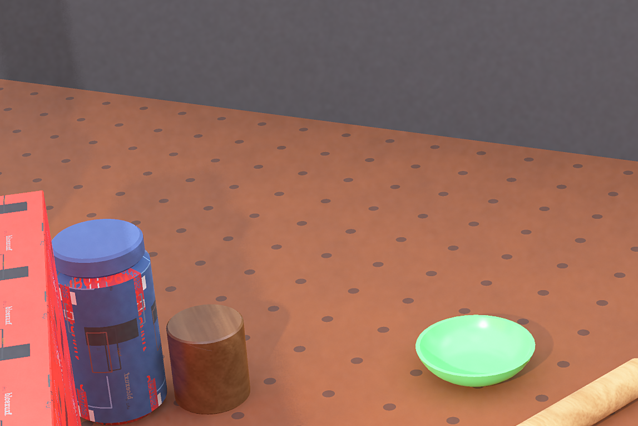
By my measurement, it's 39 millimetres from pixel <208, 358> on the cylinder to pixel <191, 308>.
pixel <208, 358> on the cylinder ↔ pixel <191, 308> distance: 39 millimetres
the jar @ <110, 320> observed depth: 757 millimetres
